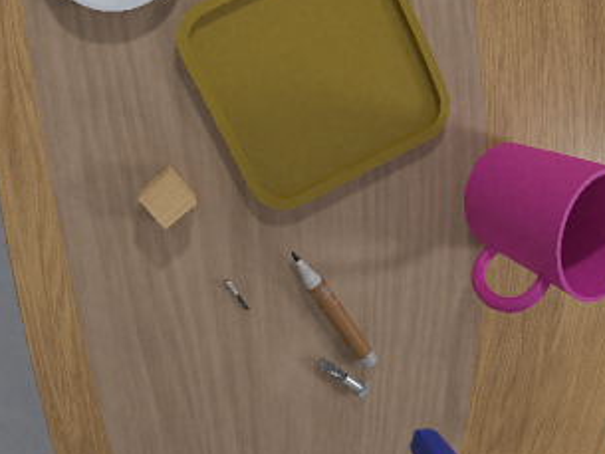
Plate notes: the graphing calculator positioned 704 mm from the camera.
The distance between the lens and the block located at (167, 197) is 309 mm.
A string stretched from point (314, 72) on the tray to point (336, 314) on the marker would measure 164 mm.
